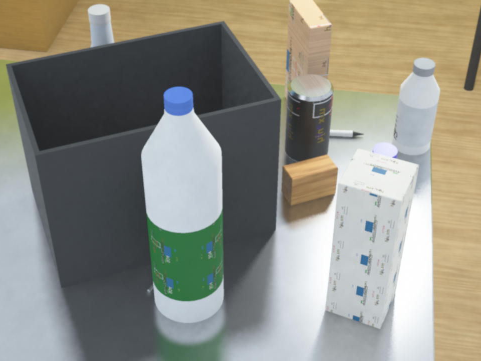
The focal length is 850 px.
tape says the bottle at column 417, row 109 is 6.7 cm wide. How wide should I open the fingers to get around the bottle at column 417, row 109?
6.7 cm
